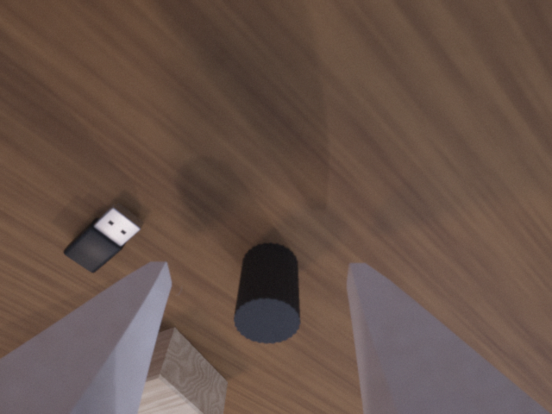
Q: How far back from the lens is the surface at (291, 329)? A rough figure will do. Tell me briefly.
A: Somewhere near 0.12 meters.
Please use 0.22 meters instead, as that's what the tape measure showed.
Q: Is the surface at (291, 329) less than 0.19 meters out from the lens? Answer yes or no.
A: no
